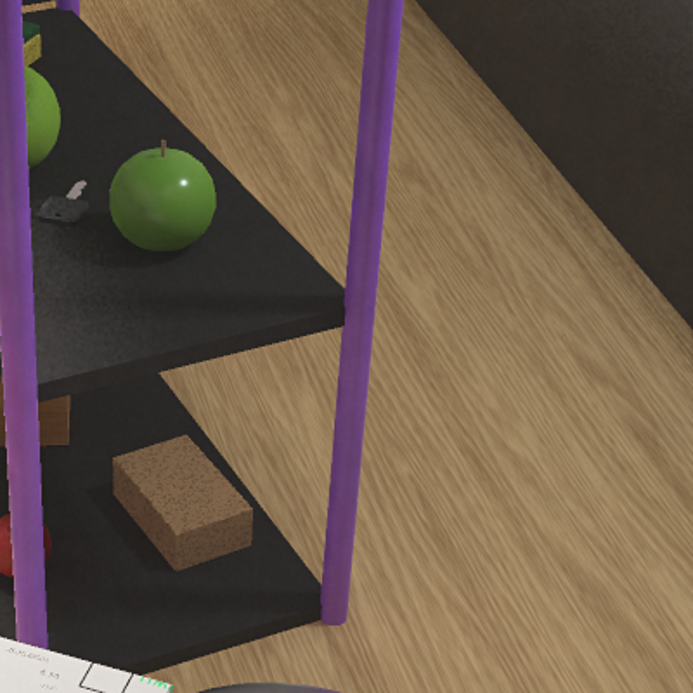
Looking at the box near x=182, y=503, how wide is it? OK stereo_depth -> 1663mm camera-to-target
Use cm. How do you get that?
Depth = 166.3 cm (given)
Opposite edges: (143, 531), (219, 471)
Span in the image = sqrt((219 - 143)**2 + (531 - 471)**2) = 97 px
Focal length ~ 1790 px
Physical span = depth * span in the image / focal length = 166.3 * 97 / 1790 = 9.0 cm
